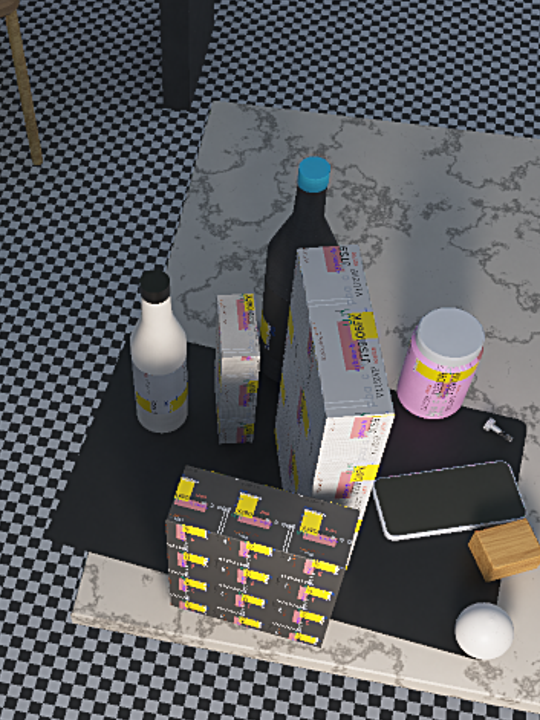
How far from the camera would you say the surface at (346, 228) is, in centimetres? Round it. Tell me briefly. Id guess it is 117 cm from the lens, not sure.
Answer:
The surface at (346, 228) is at a depth of 136 cm.
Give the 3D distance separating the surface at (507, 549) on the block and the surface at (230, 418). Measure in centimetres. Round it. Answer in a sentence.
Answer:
Between the surface at (507, 549) on the block and the surface at (230, 418), the distance is 32 cm.
